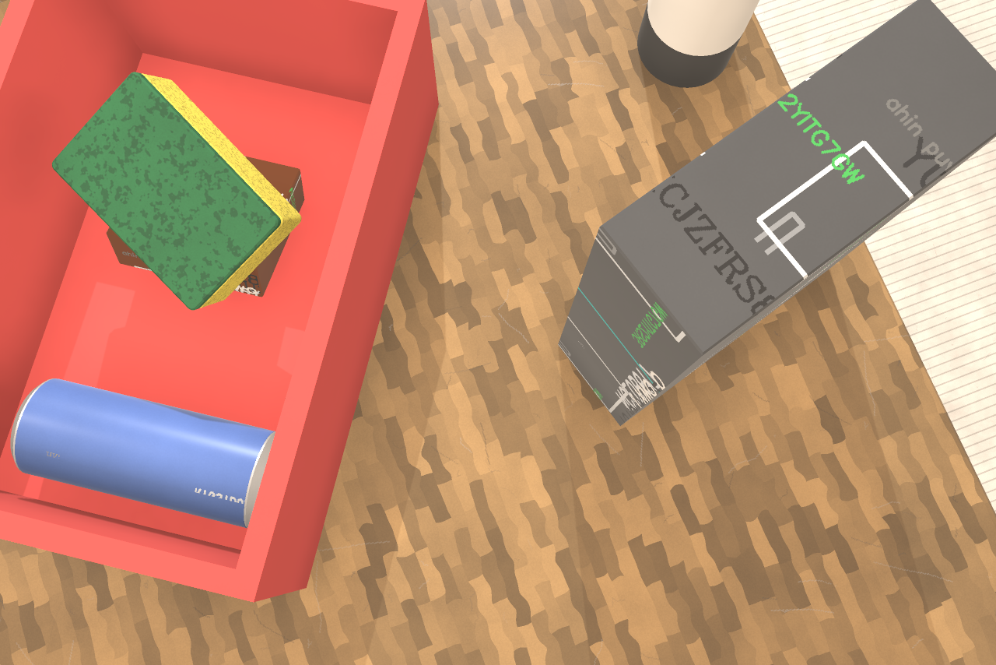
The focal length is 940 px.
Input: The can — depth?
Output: ~483 millimetres
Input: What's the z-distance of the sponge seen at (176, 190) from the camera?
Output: ~465 millimetres
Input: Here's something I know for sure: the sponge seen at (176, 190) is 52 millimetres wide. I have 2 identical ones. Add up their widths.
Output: 104 millimetres
